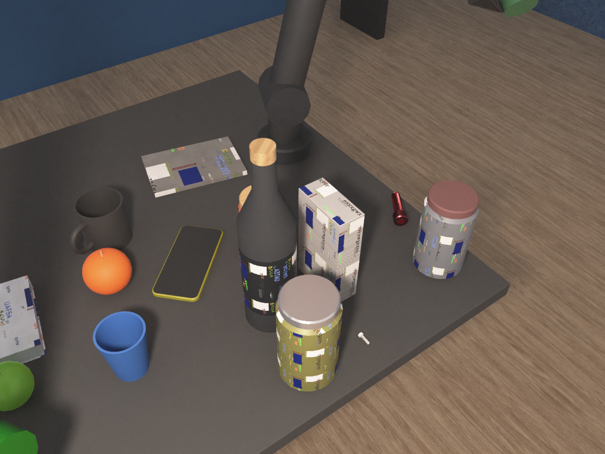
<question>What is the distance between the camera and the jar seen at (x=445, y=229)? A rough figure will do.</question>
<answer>Approximately 32 in.</answer>
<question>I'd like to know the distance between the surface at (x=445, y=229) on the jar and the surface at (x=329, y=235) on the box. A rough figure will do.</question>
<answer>They're about 7 in apart.</answer>
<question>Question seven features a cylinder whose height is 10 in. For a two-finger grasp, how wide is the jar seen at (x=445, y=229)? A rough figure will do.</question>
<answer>Looks like 3 in.</answer>
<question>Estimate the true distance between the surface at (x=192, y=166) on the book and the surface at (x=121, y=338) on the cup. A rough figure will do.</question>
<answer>Just about 16 in.</answer>
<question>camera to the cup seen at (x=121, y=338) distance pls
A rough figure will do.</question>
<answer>It's 30 in away.</answer>
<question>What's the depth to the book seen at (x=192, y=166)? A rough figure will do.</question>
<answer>I'd estimate 42 in.</answer>
